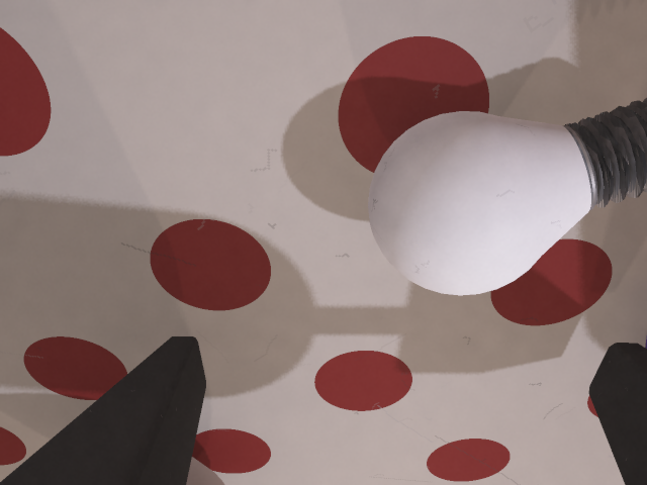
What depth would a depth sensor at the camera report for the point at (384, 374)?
5 inches
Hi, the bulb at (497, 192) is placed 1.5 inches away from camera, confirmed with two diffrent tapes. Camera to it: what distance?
1.5 inches
